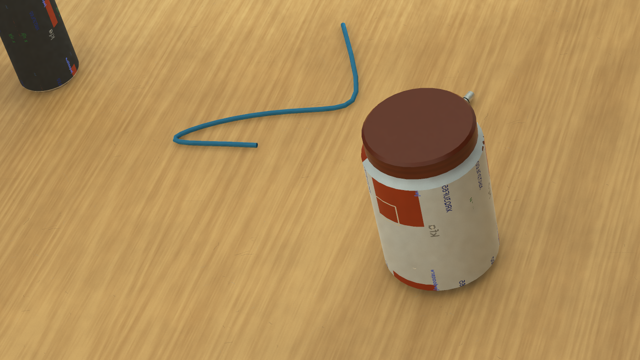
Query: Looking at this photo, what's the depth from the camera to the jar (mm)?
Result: 933 mm
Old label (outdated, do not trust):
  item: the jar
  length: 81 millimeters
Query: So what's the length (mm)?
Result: 139 mm
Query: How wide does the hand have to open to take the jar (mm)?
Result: 79 mm
